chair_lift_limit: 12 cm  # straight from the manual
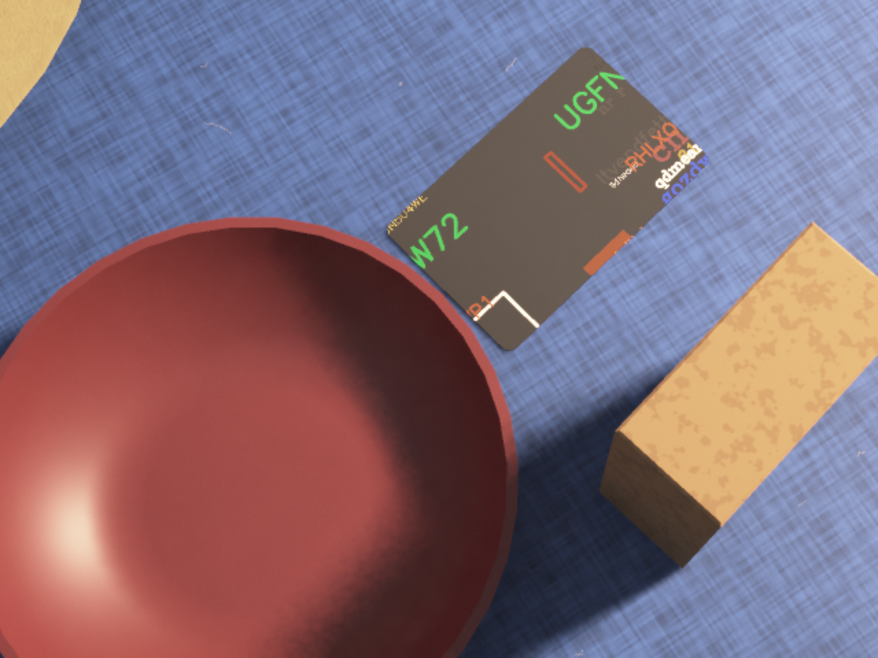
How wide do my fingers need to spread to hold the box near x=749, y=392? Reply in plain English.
Edge to edge, the box near x=749, y=392 spans 3.2 cm.
